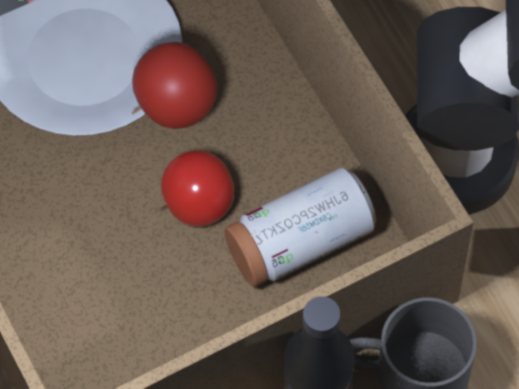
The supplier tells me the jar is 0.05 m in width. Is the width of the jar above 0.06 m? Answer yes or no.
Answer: No.
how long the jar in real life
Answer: 0.1 m end to end.
